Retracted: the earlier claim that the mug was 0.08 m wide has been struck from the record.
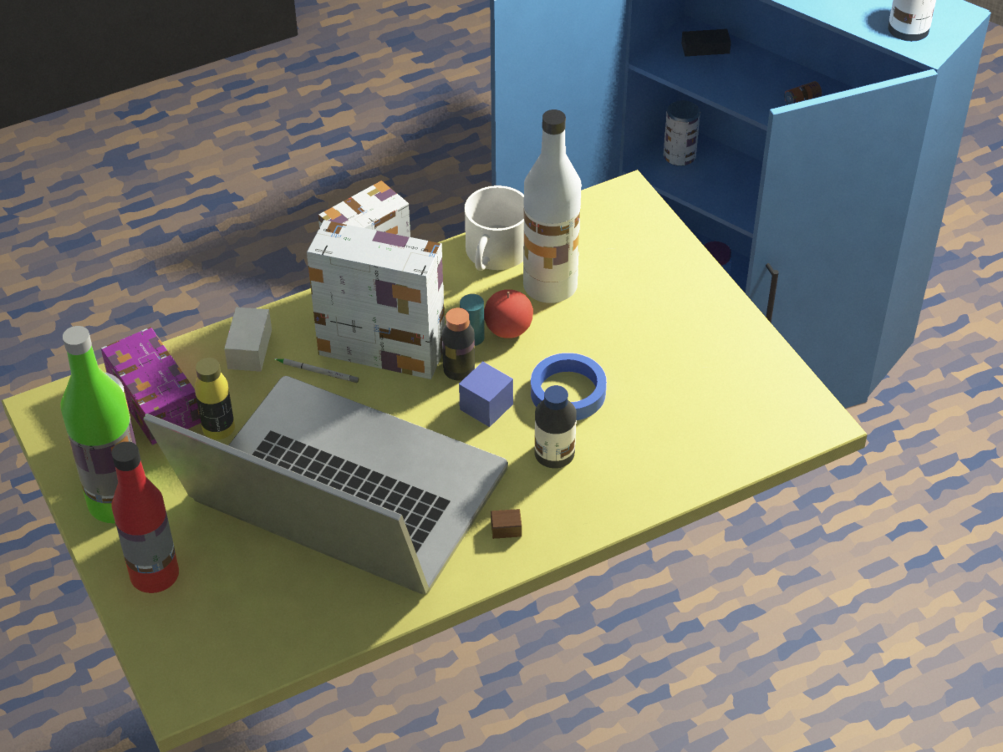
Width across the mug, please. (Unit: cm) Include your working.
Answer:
Depth ~ 255.9 cm
Edge pixels: (465, 228), (522, 228)
Apparent span = 522 - 465 = 57 px
Focal length ~ 1840 px
True span = depth * apparent span / focal length = 255.9 * 57 / 1840 = 7.9 cm
